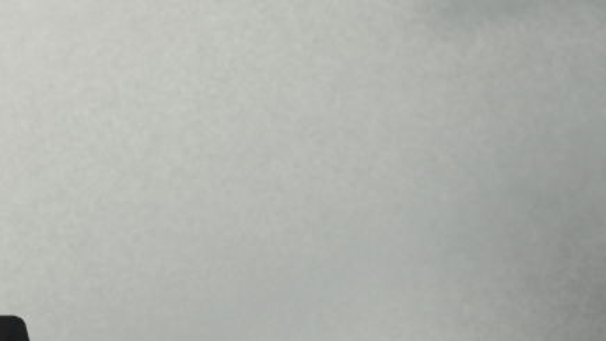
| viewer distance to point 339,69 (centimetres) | 17 |
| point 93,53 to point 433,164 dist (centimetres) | 8 |
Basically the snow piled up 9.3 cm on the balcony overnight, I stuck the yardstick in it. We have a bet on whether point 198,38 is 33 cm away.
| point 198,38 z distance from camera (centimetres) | 17 |
